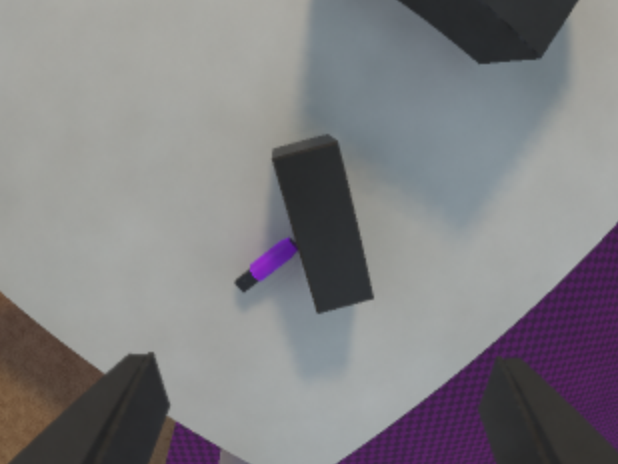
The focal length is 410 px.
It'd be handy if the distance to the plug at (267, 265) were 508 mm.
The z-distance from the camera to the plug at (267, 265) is 217 mm.
